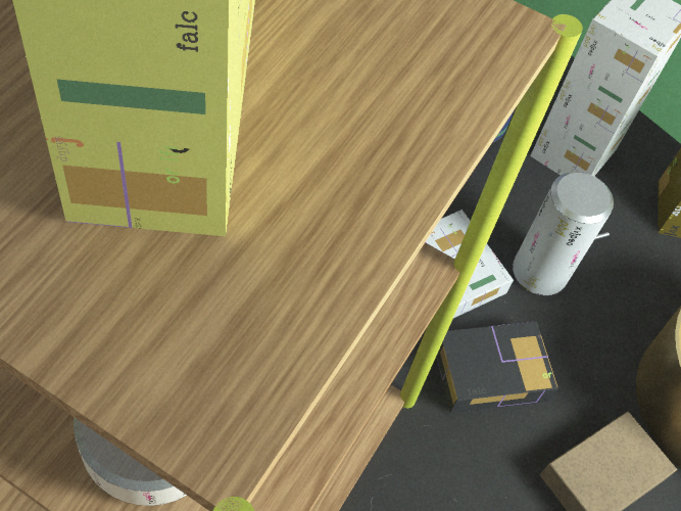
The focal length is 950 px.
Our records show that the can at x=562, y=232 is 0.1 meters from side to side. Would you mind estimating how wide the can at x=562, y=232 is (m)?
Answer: 0.1 meters, as you mentioned.
